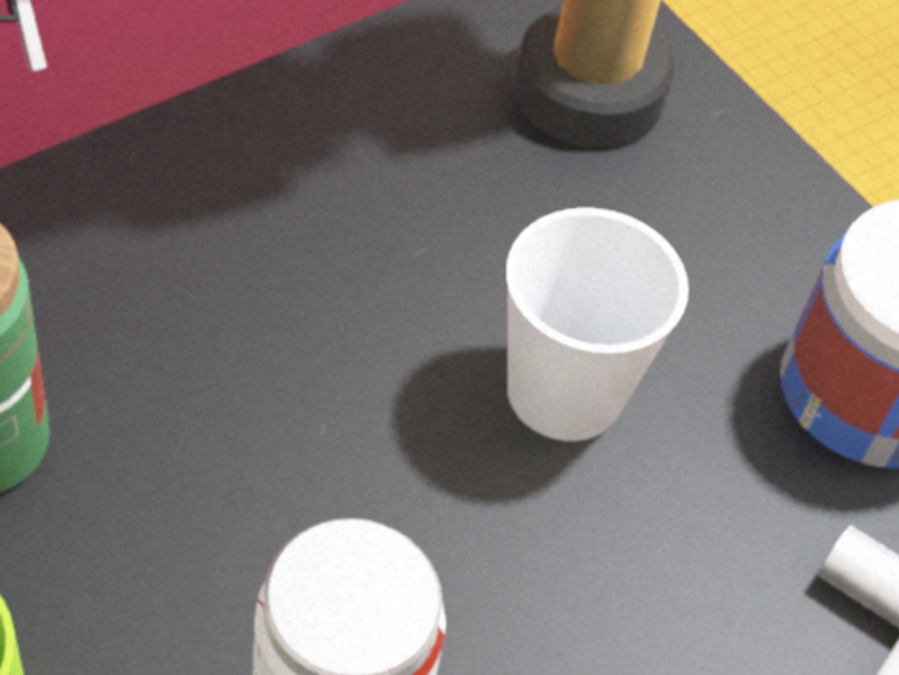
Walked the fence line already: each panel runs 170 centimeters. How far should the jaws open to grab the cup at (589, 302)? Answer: 7.5 centimeters.
